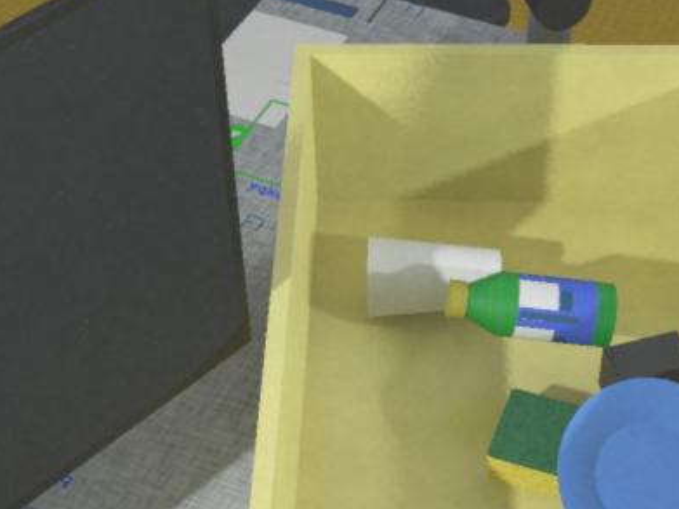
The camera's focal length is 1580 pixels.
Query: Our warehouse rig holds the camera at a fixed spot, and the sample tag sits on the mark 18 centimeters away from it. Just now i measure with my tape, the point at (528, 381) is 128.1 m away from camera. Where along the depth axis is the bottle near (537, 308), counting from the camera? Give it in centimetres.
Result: 121.5 centimeters.
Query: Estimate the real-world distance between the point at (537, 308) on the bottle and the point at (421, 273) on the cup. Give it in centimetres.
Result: 11.7 centimeters.
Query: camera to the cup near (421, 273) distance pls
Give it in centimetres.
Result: 129.1 centimeters.
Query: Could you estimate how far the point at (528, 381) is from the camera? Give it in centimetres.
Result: I think there's been a mix-up: it looks like 128.1 centimeters, not 128.1 m.
